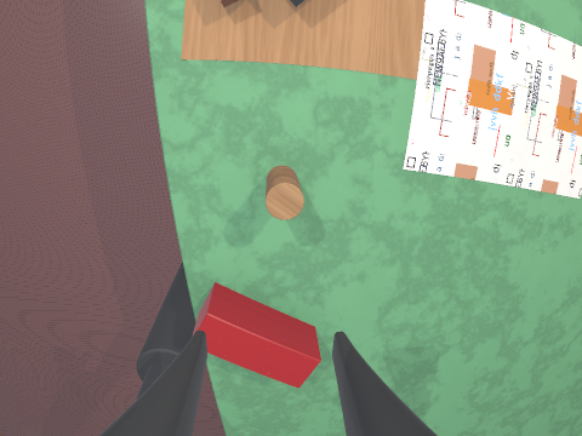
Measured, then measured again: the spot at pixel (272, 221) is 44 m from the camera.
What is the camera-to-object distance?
That 44 m doesn't fit this picture. I'd estimate 43.8cm.
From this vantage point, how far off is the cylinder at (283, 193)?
approx. 34.3cm
